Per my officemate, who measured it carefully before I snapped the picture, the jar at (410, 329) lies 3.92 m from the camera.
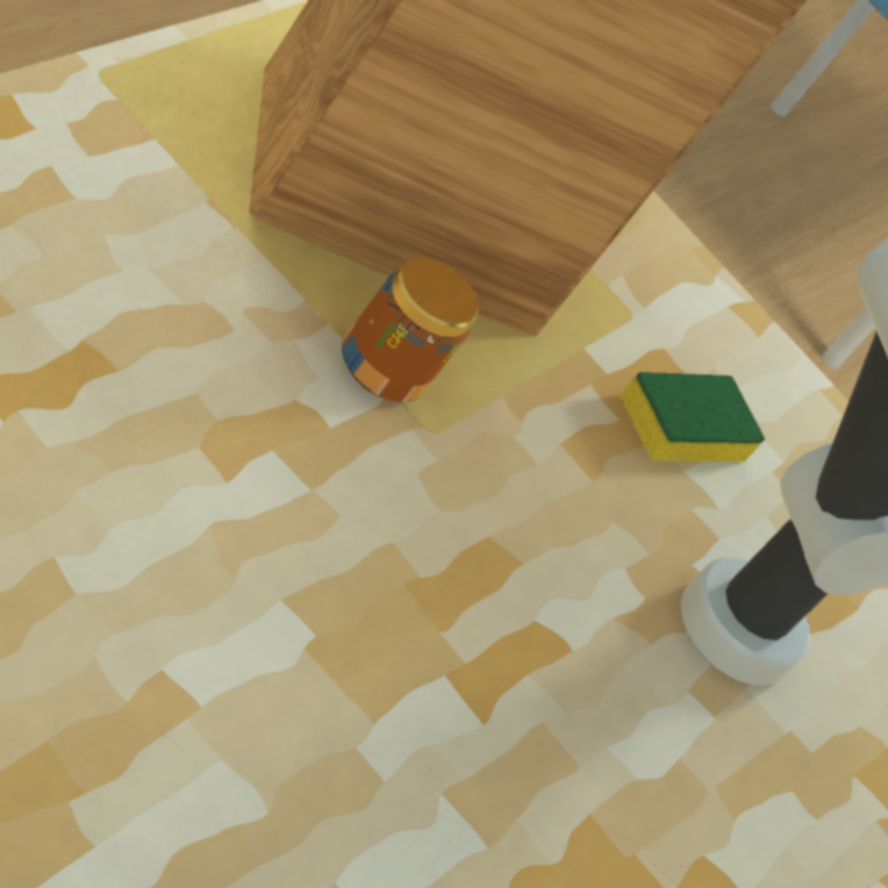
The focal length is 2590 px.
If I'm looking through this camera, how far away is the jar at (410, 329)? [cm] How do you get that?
Depth = 392.0 cm (as stated)
Answer: 392.0 cm
